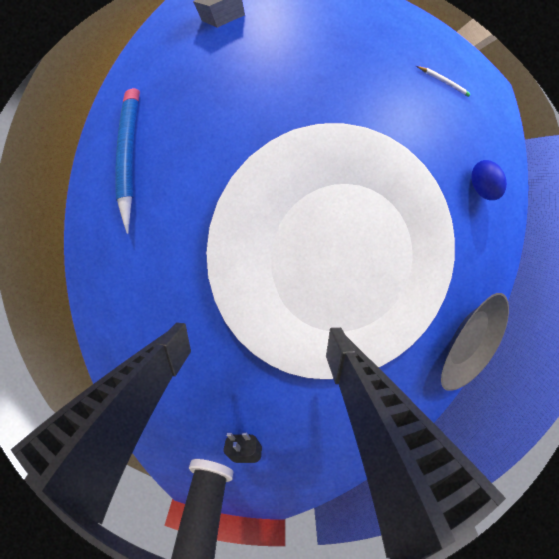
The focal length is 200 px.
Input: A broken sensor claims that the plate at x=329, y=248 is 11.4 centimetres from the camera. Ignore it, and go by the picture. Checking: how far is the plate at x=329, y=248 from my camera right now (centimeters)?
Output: 14.7 centimetres
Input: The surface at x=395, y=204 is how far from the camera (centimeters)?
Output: 13.5 centimetres
